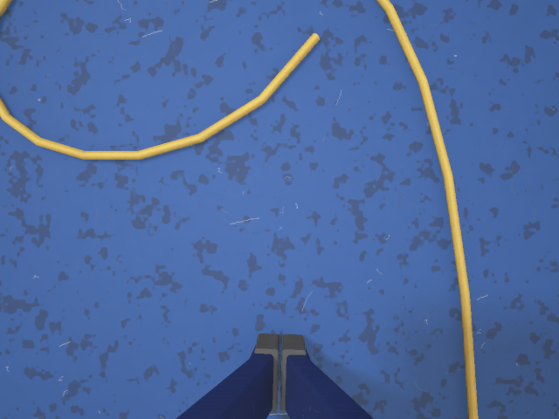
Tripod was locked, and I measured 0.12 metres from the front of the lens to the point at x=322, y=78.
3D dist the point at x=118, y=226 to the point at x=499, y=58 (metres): 0.14
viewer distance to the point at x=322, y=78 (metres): 0.12
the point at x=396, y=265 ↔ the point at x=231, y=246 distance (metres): 0.056
